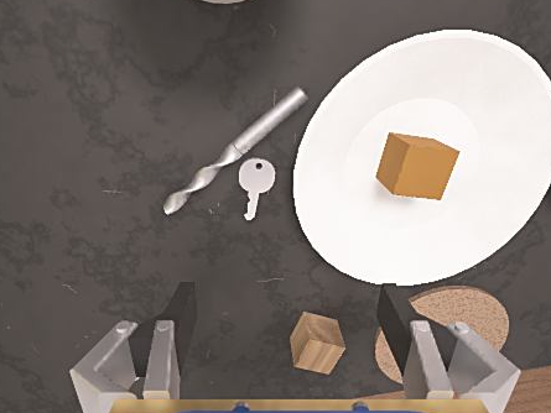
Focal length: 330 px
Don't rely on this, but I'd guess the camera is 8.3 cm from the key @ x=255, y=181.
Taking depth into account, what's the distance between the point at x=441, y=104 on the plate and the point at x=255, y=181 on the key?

~10.9 cm

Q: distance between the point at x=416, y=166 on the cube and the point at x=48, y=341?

~27.2 cm

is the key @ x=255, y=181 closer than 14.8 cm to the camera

No

